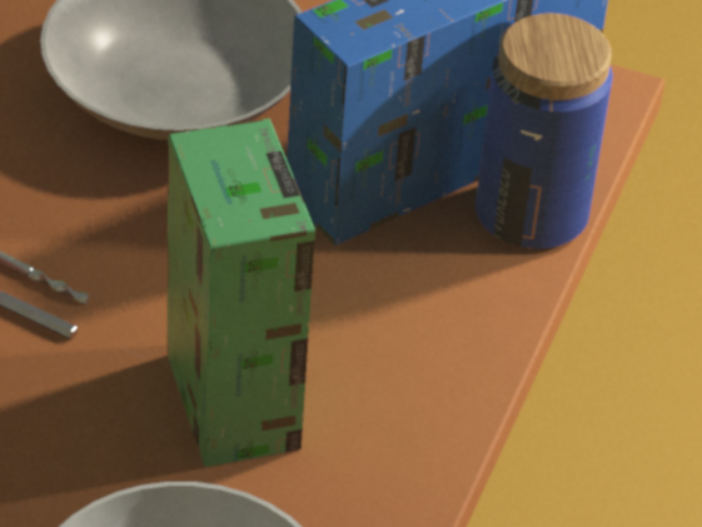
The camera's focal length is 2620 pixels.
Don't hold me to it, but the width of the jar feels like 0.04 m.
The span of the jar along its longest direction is 0.15 m.
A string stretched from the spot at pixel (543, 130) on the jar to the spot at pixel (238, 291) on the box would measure 0.26 m.
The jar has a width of 0.07 m.
